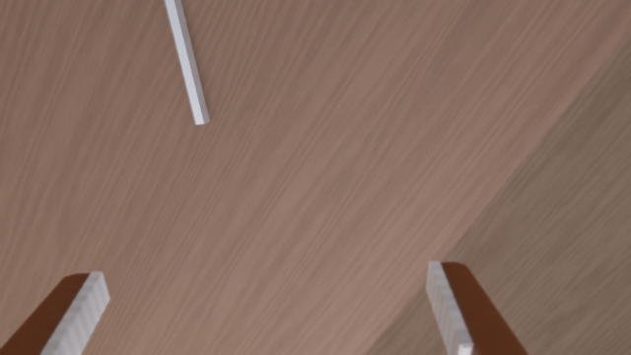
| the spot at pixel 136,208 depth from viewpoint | 0.217 m |
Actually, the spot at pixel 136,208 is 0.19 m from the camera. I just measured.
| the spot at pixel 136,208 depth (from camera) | 0.19 m |
